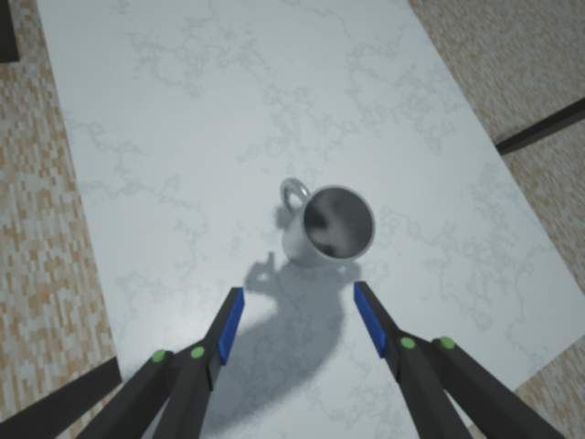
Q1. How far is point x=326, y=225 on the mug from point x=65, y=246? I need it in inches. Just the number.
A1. 45.5

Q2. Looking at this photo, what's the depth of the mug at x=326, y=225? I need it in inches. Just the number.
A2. 12.3

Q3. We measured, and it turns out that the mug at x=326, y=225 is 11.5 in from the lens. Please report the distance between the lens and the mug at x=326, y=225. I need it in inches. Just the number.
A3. 11.5

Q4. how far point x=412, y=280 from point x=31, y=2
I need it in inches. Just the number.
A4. 78.3

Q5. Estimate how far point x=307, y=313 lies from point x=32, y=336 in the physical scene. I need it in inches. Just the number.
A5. 42.7

